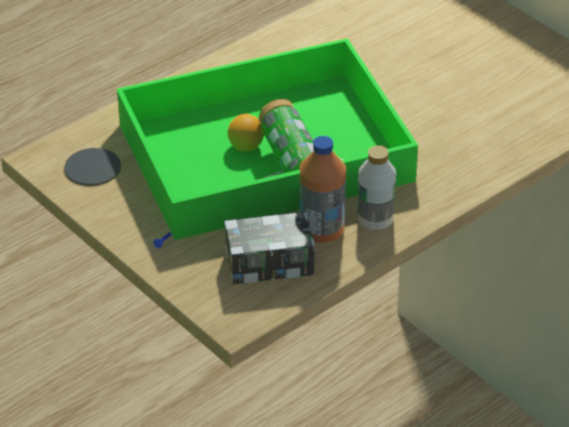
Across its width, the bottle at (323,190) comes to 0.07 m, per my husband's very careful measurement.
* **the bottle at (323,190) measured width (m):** 0.07
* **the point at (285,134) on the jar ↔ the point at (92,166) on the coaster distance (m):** 0.33
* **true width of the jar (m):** 0.06
